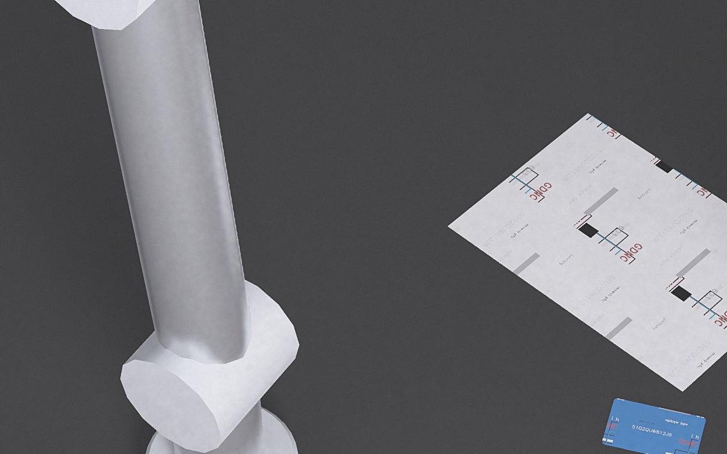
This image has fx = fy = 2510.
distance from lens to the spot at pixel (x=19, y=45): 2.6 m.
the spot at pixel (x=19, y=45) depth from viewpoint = 2.6 m
